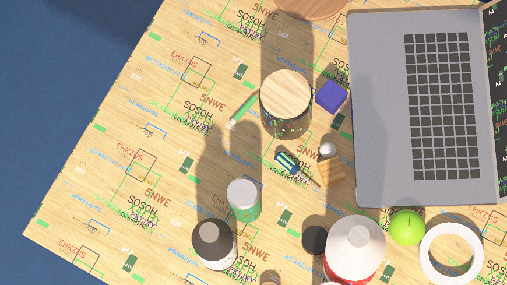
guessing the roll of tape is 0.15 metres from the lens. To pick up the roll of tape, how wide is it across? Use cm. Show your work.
Depth ≈ 179.9 cm
Edge pixels: (427, 231), (473, 277)
Span in the image = √((473 - 427)² + (277 - 231)²) = 65 px
Focal length ≈ 1090 px
Physical span = depth × span in the image / focal length = 179.9 × 65 / 1090 = 10.7 cm
